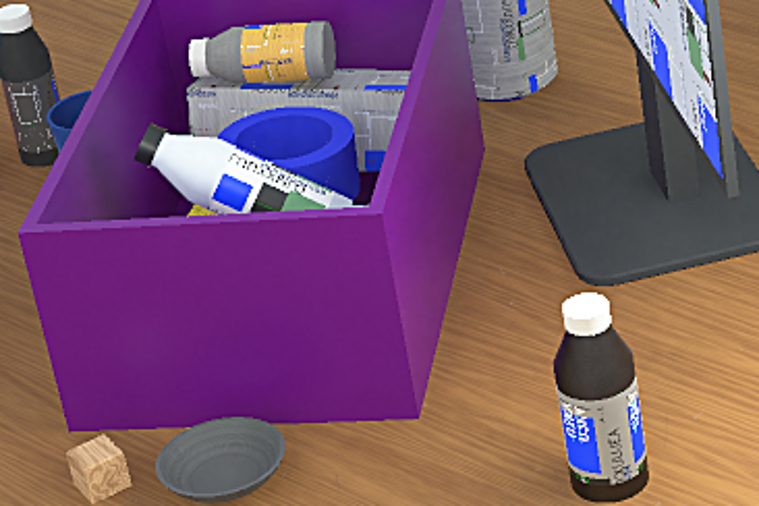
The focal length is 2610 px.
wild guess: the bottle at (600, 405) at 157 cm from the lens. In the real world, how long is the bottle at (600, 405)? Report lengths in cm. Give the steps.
Distance from the camera ~ 170.2 cm
Edges: (583, 295), (613, 501)
Size in the image = sqrt((613 - 583)**2 + (501 - 295)**2) = 208 px
True size = distance from the camera * size in the image / focal length = 170.2 * 208 / 2610 = 13.6 cm
